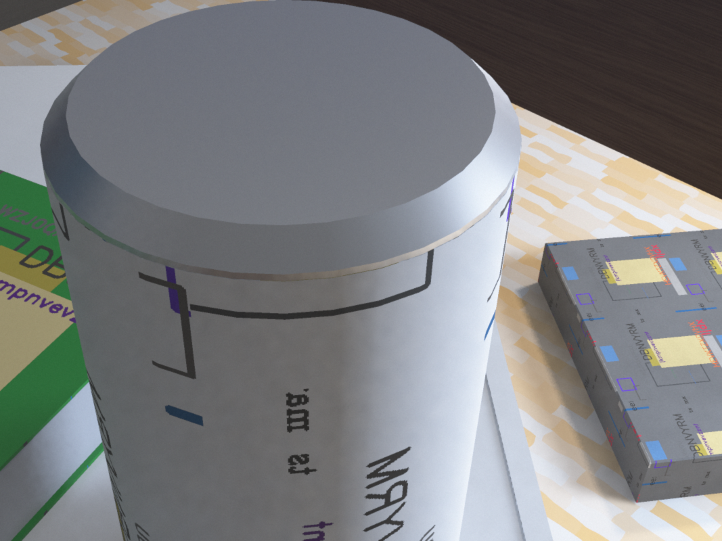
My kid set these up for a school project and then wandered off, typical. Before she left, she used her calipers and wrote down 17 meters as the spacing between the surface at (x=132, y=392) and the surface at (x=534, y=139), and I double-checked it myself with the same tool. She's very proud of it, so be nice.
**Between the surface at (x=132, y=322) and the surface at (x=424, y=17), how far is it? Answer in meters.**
2.751 meters

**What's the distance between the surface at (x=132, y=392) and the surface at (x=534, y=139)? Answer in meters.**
About 0.649 meters, going by the photo. Is 17 meters a typo?

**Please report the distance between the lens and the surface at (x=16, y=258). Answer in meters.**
0.257 meters

